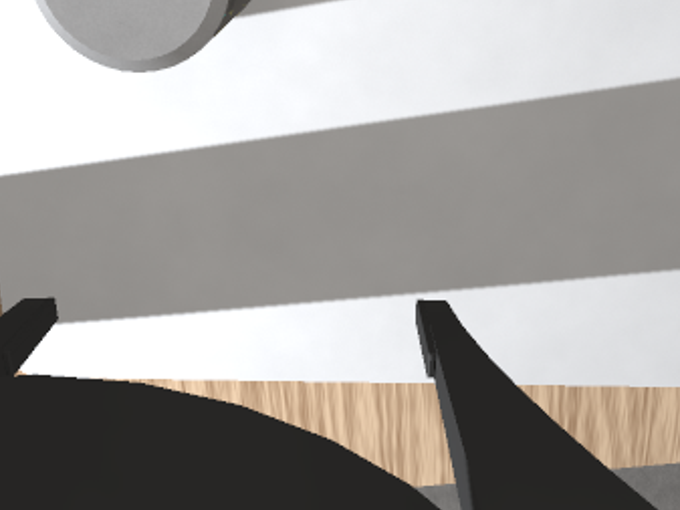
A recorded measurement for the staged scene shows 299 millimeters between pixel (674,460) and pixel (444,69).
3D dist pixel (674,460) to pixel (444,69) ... 299 millimeters
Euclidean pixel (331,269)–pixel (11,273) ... 170 millimeters
